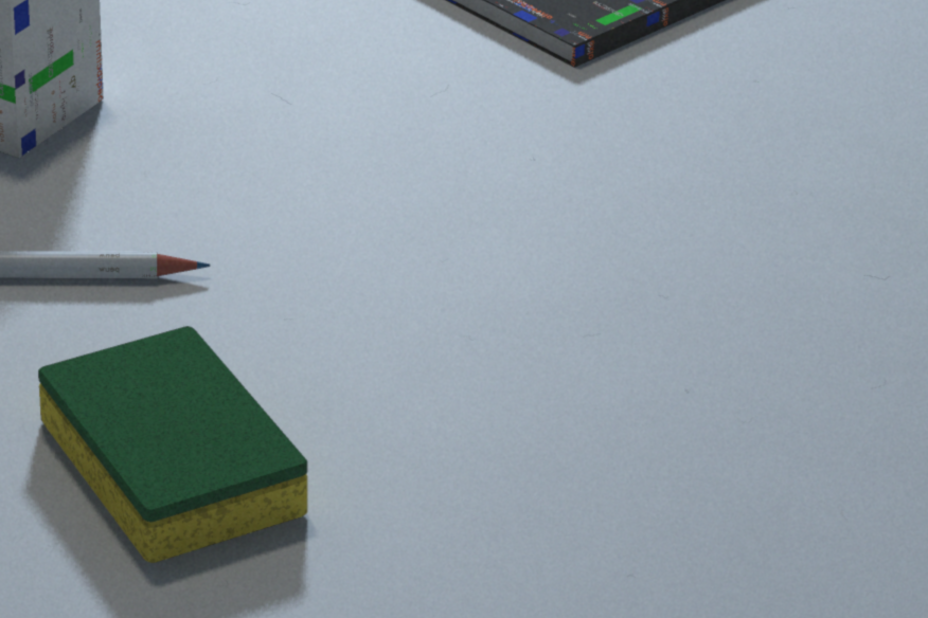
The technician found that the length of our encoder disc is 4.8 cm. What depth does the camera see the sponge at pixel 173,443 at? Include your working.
Physical size ≈ 7.4 cm
Edge pixels: (98, 497), (244, 388)
Size in pixels = sqrt((244 - 98)^2 + (497 - 388)^2) = 182 px
Focal length ≈ 2930 px
Distance from the camera = focal length * physical size / size in pixels = 2930 * 7.4 / 182 = 119.1 cm
